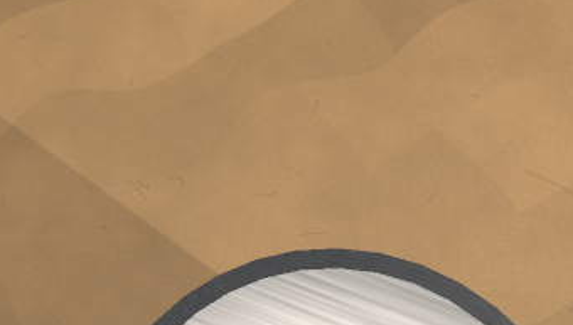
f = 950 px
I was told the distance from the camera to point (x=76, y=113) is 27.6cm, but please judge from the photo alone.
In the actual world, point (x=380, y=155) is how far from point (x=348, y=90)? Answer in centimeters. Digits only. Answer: 2.2
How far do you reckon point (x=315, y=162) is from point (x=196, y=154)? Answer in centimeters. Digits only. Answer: 3.4
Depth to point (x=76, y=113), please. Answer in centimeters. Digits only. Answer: 27.4
